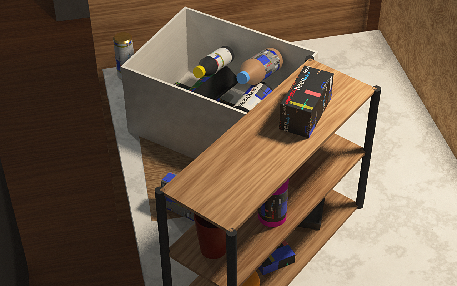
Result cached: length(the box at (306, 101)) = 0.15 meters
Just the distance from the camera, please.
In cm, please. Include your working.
Real size = 15.0 cm (as stated)
Edge pixels: (288, 131), (323, 70)
Size in the image = √((323 - 288)² + (131 - 70)²) = 70 px
Focal length ≈ 880 px
Depth = focal length · real size / size in the image = 880 · 15.0 / 70 = 188.6 cm
